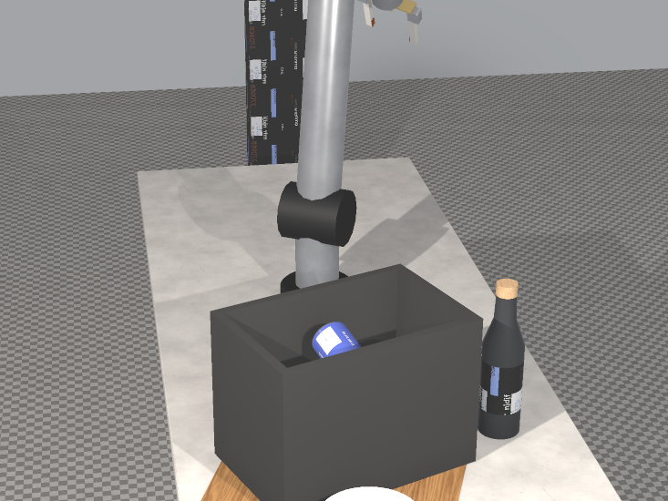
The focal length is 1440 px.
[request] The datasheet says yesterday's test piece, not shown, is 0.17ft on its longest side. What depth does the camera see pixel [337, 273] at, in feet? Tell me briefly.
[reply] The distance between the lens and pixel [337, 273] is 7.9ft.
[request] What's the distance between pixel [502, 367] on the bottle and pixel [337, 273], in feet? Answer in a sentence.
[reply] In the real scene, pixel [502, 367] on the bottle and pixel [337, 273] are separated by 1.6ft, point to point.
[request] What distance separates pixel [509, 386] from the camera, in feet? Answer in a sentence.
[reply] Seen from the camera, pixel [509, 386] lies at a depth of 6.5ft.
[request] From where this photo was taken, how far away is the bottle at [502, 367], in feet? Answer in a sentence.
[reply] The bottle at [502, 367] has a depth from the camera of 6.5ft.
